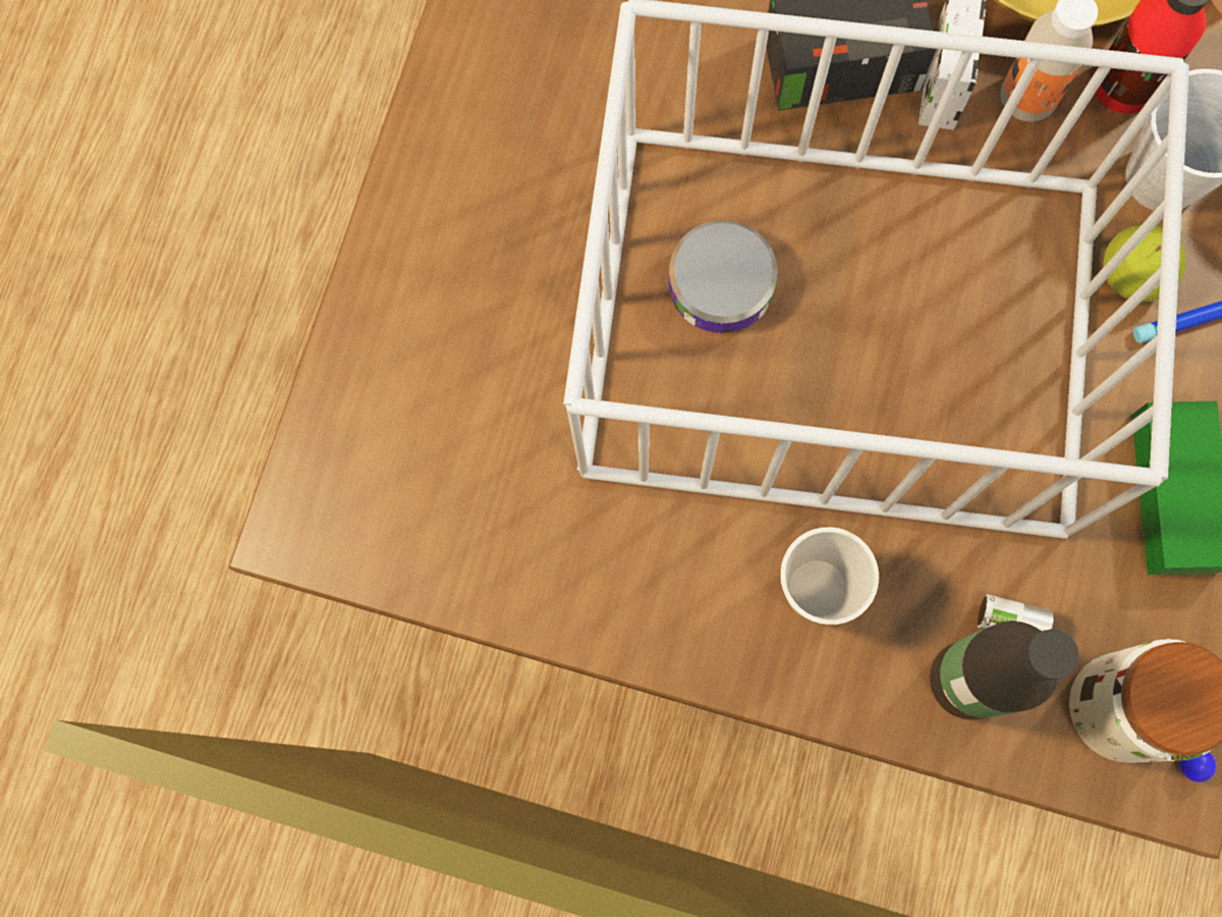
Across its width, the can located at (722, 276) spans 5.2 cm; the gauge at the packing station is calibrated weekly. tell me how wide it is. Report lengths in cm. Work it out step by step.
Actual size ≈ 5.2 cm (from the question)
Answer: 5.2 cm
